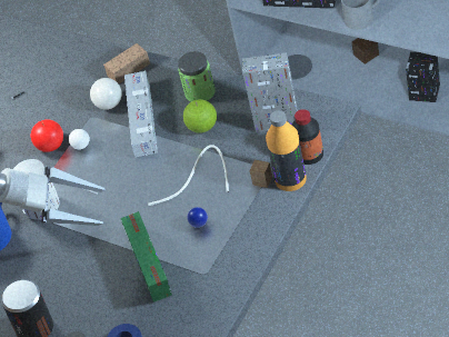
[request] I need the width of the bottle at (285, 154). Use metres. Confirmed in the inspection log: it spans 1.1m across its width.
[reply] About 0.06m, going by the photo. Is 1.1m a typo?
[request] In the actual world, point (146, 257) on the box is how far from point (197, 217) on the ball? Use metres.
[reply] 0.14m
